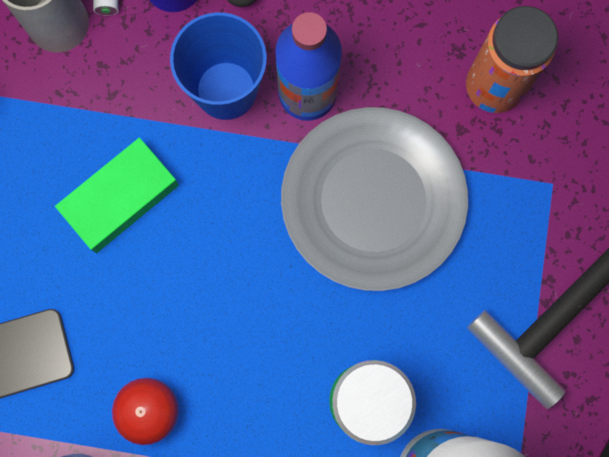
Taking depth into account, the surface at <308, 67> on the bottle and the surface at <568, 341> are 38.3 cm apart.
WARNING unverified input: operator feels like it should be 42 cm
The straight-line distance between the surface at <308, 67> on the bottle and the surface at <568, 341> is 38.3 cm.
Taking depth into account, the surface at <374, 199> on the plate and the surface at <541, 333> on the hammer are 21.4 cm apart.
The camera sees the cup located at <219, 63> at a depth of 99.1 cm.
